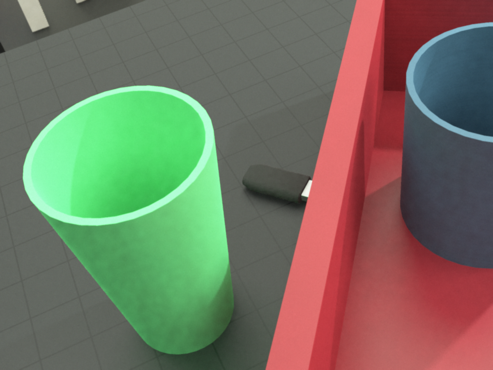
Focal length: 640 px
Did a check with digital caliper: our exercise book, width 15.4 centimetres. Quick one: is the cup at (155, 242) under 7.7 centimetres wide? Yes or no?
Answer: yes
